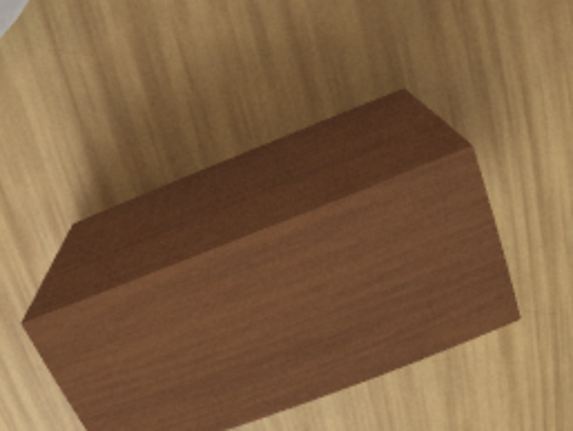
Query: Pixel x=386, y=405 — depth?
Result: 33.6cm
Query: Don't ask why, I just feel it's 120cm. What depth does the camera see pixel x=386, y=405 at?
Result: 33.6cm
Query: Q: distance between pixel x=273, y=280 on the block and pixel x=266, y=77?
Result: 9.6cm
